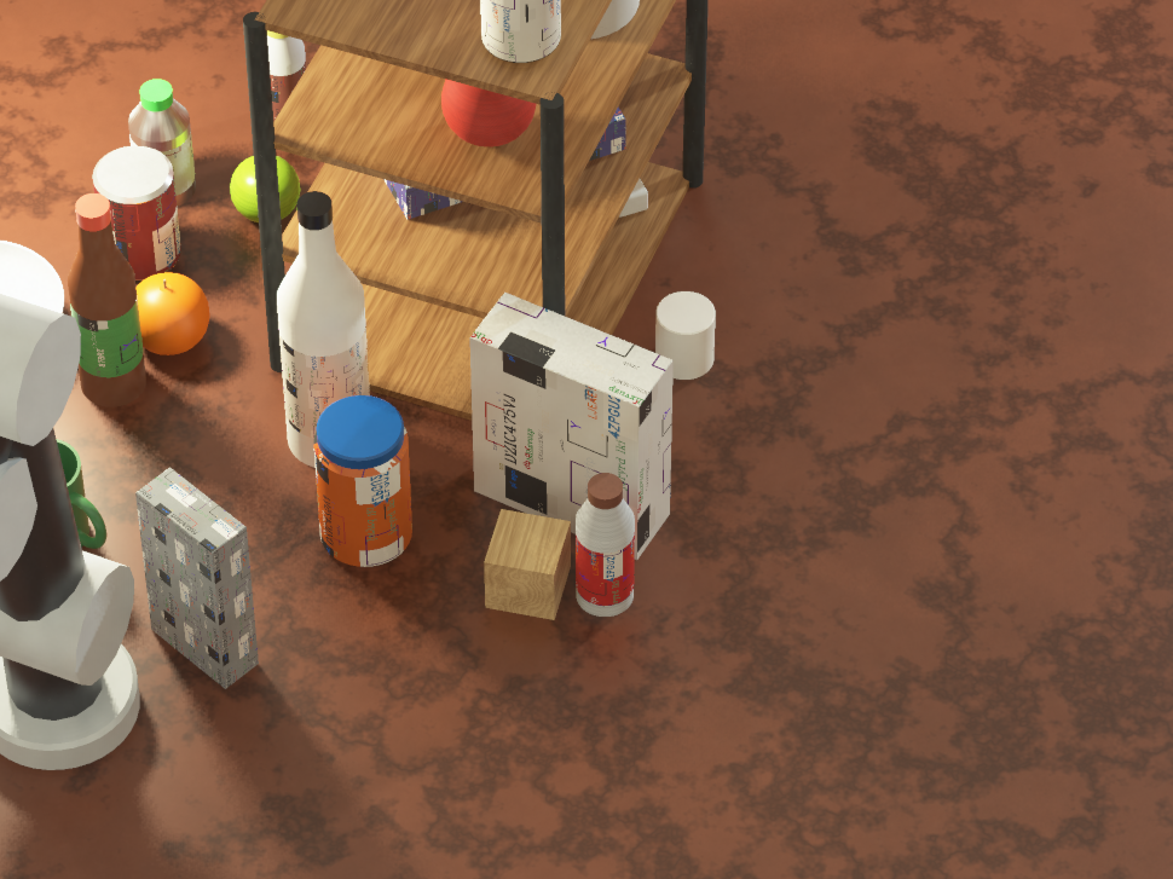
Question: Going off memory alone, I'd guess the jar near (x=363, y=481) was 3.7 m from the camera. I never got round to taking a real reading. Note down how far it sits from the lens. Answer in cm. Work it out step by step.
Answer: True size ≈ 7.9 cm
Edges: (318, 483), (409, 478)
Apparent size = √((409 - 318)² + (483 - 478)²) = 91 px
Focal length ≈ 4530 px
Depth = focal length × true size / apparent size = 4530 × 7.9 / 91 = 393.3 cm
